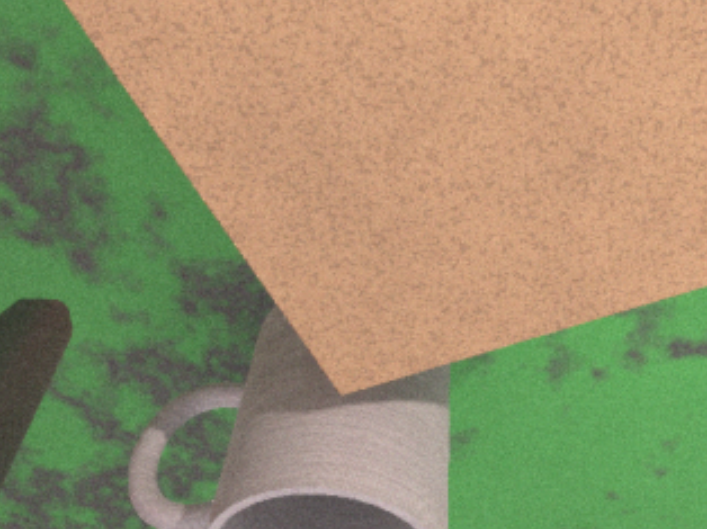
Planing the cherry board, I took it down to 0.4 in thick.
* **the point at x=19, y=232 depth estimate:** 13.8 in.
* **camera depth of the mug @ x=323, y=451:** 11.2 in.
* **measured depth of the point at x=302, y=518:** 13.9 in.
